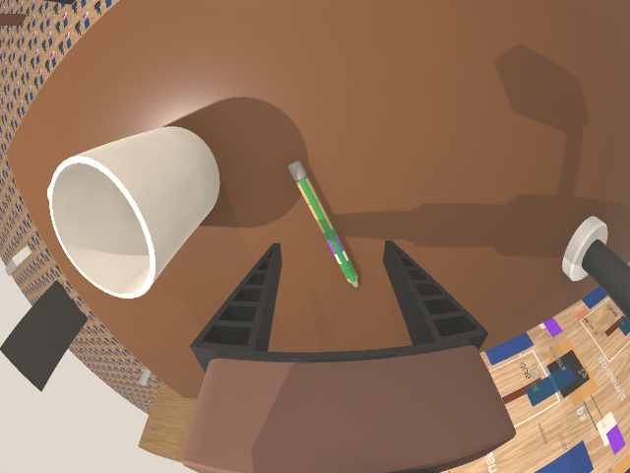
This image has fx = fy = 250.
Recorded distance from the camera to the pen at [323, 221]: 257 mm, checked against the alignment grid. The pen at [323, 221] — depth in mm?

257 mm

